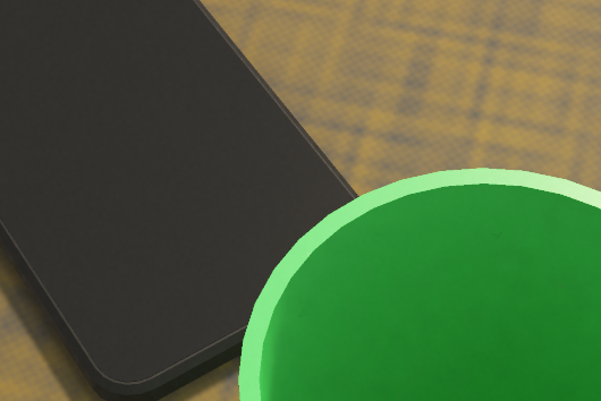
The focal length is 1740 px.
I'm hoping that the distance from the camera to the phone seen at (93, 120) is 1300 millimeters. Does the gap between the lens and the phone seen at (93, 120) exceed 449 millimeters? no
